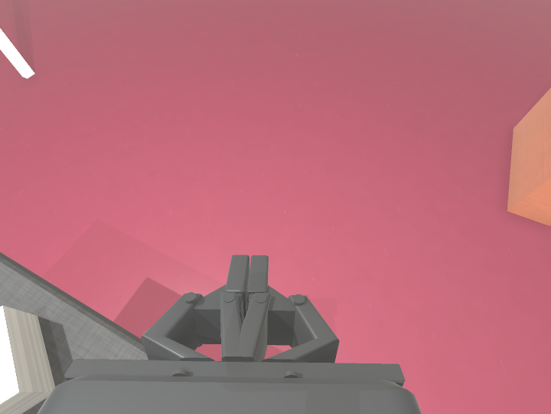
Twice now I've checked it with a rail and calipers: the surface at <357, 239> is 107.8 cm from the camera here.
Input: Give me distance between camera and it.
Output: 107.8 cm
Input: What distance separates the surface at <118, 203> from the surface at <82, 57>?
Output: 115.4 cm
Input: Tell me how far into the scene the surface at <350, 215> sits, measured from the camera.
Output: 113.5 cm
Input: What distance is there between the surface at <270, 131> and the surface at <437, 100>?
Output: 90.2 cm
